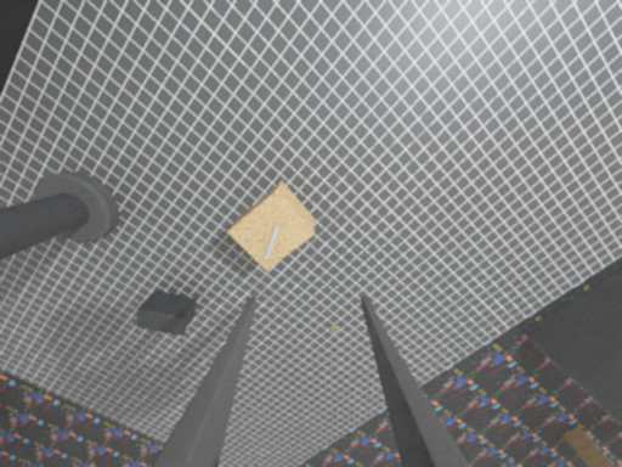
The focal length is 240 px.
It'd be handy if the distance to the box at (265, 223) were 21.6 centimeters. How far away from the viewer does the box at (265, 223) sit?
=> 26.9 centimeters
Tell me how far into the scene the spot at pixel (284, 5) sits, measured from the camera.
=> 24.7 centimeters
